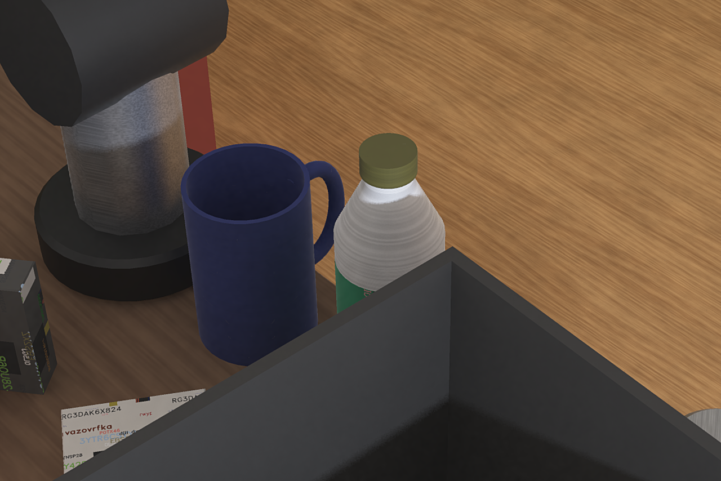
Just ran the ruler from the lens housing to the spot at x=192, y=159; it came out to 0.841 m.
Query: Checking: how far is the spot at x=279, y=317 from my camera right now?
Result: 0.744 m
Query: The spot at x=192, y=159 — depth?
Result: 0.841 m
